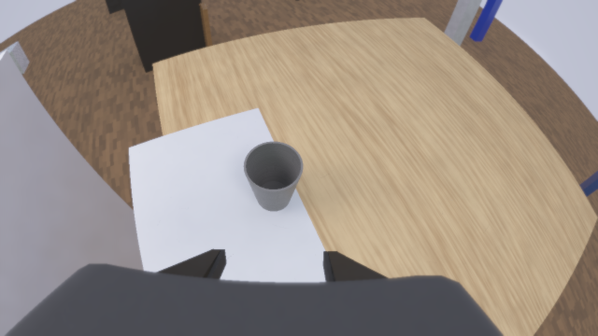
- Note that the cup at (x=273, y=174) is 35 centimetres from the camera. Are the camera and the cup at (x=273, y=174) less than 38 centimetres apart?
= Yes.
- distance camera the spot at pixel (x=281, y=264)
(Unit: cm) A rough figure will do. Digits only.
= 31
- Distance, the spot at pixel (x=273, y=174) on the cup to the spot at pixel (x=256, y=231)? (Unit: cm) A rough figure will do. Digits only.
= 8
